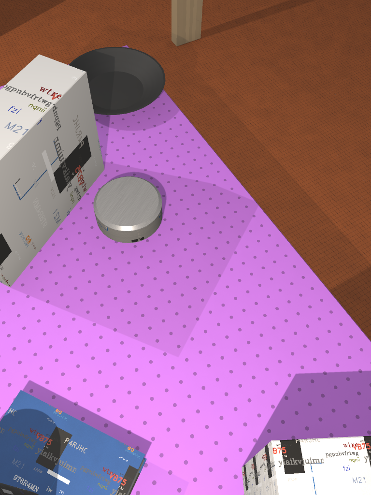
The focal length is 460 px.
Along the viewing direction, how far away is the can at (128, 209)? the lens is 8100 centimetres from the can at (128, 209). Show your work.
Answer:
8100 centimetres can't be right, so I'll go by the picture.
Actual size ≈ 8.3 cm
Opposite edges: (93, 209), (162, 209)
Apparent size = 162 - 93 = 69 px
Depth = focal length * actual size / apparent size = 460 * 8.3 / 69 = 55.3 cm
